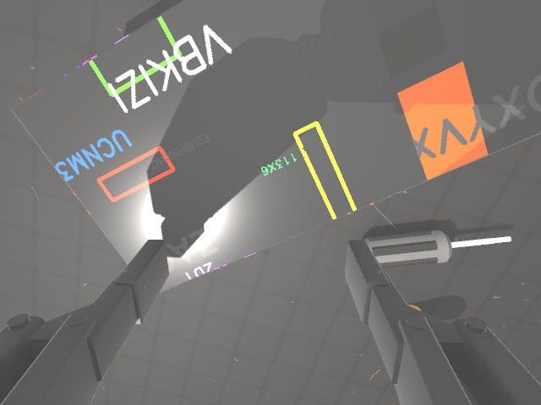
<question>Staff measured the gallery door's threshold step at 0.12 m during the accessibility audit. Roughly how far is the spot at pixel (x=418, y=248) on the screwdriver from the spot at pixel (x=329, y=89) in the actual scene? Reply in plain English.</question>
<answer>approx 0.13 m</answer>
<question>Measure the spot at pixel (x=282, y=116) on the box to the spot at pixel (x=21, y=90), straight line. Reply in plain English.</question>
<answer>Roughly 0.18 m.</answer>
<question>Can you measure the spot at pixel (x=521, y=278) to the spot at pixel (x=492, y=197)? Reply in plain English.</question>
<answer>Approximately 0.07 m.</answer>
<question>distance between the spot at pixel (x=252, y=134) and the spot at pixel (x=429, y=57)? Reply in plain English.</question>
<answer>0.07 m or so.</answer>
